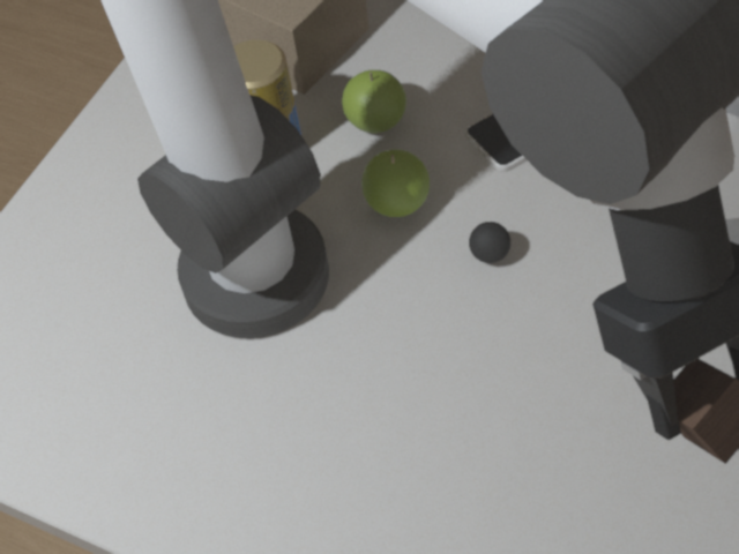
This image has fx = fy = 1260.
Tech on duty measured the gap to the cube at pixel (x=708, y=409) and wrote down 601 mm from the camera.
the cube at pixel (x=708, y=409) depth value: 601 mm
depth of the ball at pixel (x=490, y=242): 958 mm
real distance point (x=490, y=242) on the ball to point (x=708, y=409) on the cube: 375 mm
